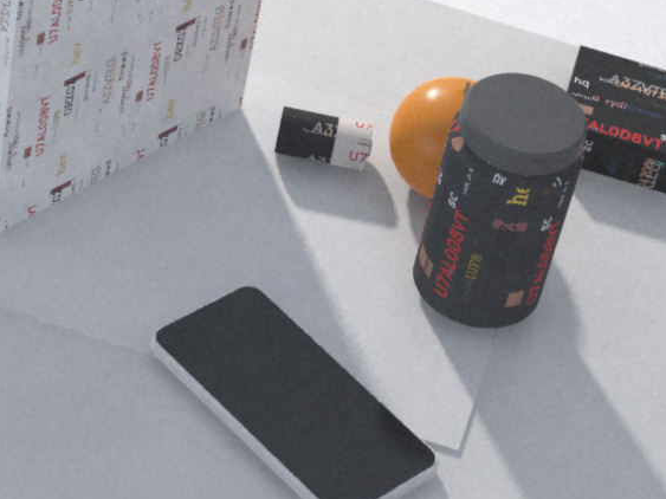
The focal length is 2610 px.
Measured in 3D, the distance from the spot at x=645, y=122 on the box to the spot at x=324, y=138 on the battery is 0.19 meters.
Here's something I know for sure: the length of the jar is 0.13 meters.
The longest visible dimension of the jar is 0.13 meters.
